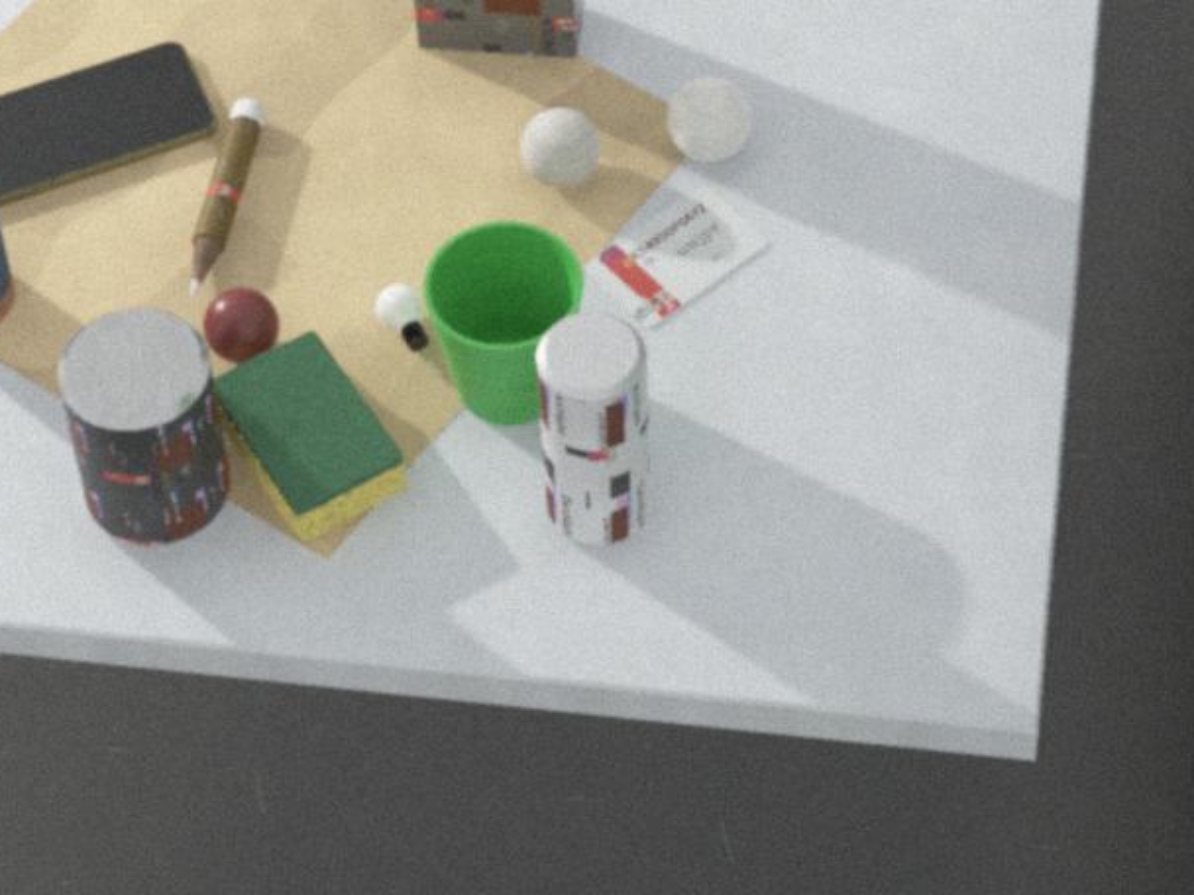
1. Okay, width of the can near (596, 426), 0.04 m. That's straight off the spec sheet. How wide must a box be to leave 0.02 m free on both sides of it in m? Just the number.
0.08
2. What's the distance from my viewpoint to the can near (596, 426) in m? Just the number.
1.52
